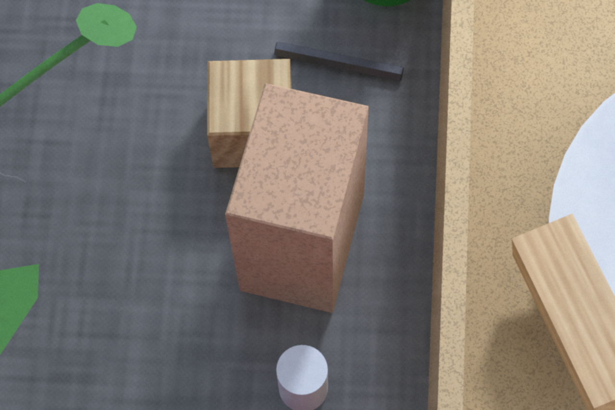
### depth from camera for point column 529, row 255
62.1 cm.

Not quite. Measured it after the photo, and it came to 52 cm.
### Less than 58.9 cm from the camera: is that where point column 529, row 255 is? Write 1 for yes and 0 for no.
1

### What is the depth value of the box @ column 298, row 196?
48.3 cm.

